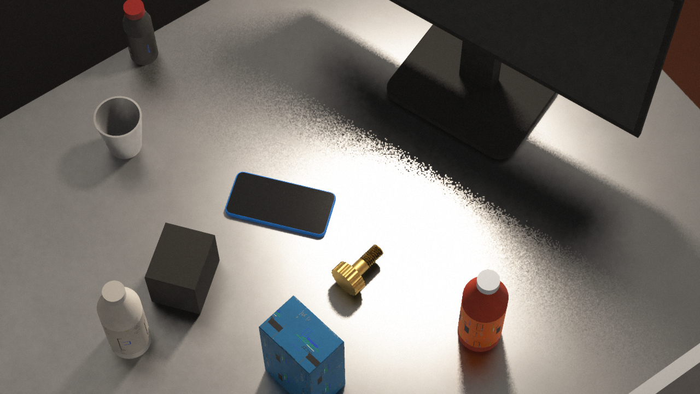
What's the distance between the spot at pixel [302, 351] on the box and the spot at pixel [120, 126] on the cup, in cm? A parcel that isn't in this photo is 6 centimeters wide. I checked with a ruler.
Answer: 52
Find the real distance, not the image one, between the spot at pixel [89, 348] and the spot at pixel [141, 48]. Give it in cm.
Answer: 47
